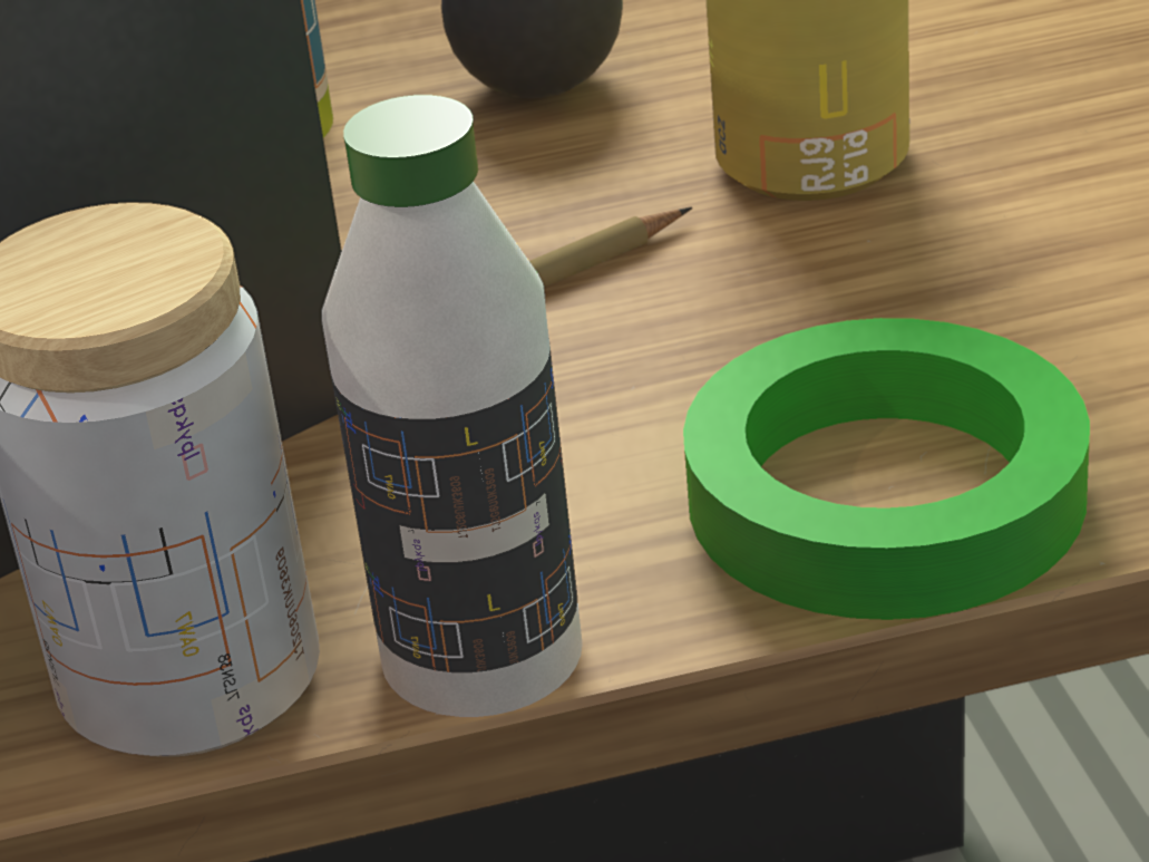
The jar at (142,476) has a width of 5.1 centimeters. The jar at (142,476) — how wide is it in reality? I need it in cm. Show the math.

Real span ≈ 5.1 cm (your figure)
So the width is 5.1 cm.
